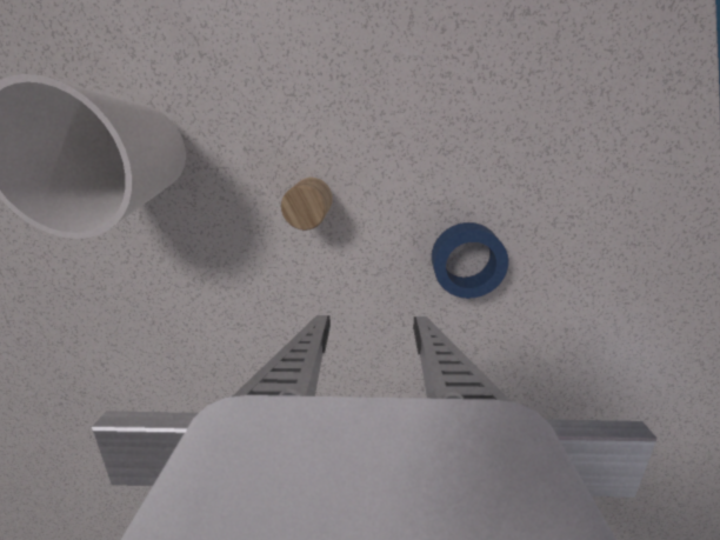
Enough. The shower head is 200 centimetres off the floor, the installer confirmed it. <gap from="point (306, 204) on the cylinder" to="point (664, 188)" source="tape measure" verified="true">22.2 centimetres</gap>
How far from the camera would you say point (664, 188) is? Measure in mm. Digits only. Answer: 240
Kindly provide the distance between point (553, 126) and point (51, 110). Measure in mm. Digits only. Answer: 277
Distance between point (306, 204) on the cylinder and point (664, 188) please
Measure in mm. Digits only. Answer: 222
